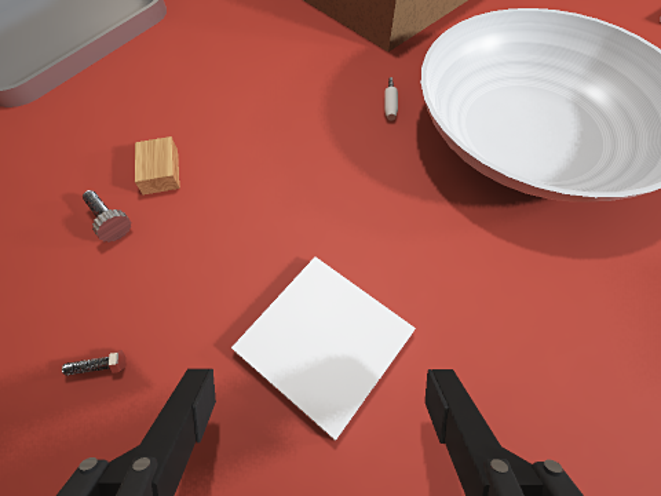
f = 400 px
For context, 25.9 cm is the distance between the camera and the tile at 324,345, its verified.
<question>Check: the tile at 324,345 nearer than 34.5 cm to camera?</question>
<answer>Yes</answer>
